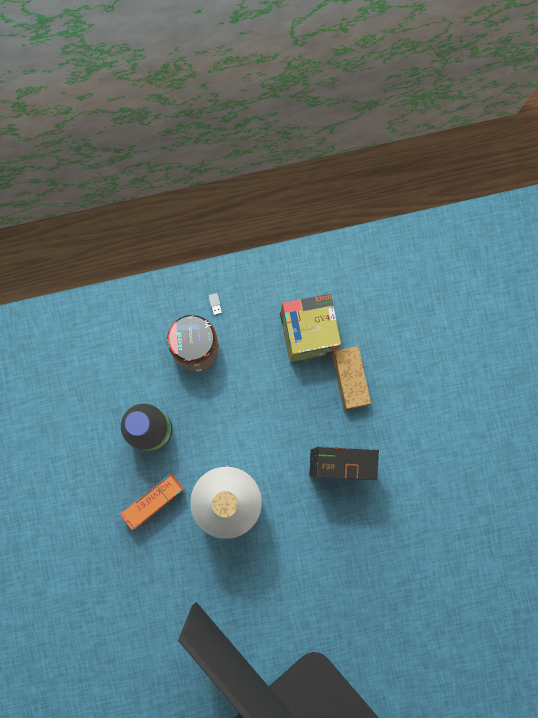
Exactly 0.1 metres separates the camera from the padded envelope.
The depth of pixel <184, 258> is 2.41 metres.
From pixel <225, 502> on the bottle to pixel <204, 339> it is 0.27 metres.
